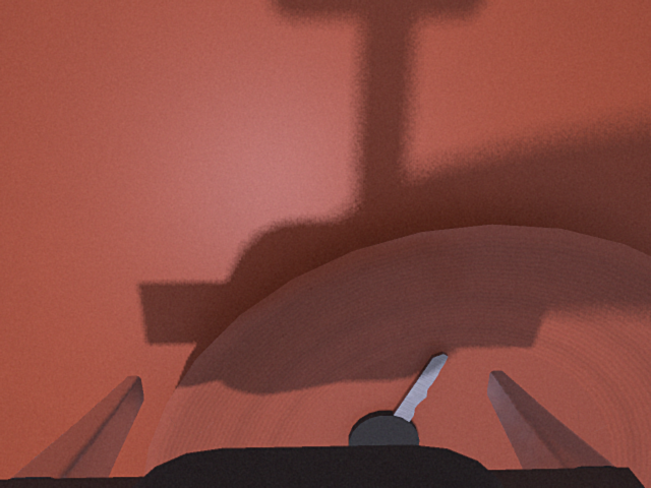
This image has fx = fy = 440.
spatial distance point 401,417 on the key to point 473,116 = 0.111 meters
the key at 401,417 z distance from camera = 0.168 meters
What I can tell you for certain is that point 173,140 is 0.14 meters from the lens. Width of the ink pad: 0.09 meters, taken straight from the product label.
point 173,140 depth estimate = 0.14 meters
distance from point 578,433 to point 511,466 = 0.029 meters
